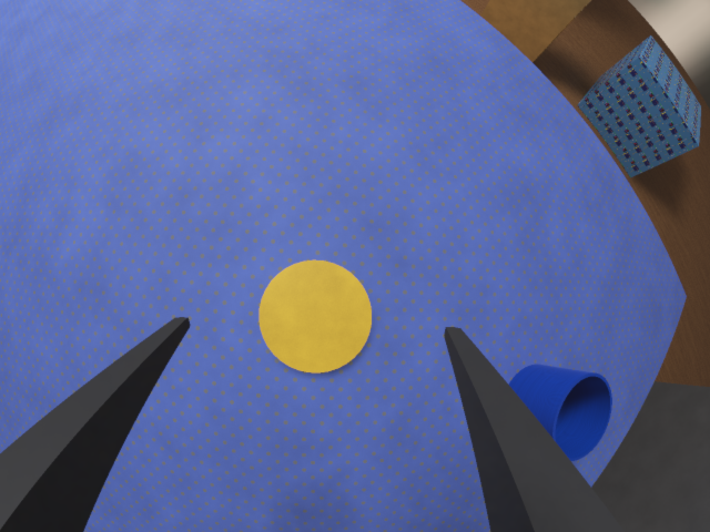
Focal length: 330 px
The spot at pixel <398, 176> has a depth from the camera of 31 centimetres.
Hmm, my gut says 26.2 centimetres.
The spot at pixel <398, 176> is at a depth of 31 centimetres.
